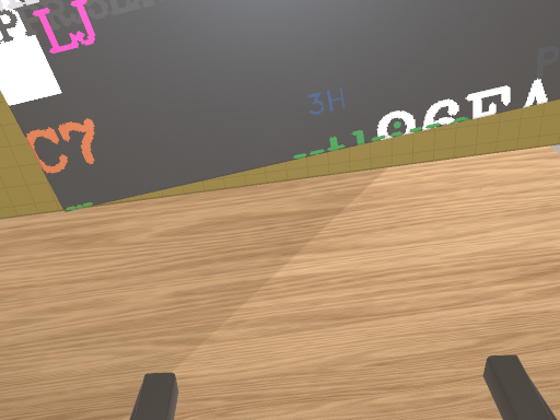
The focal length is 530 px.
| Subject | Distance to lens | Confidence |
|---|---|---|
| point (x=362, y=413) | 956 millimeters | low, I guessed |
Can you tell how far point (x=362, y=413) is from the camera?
1317 millimeters
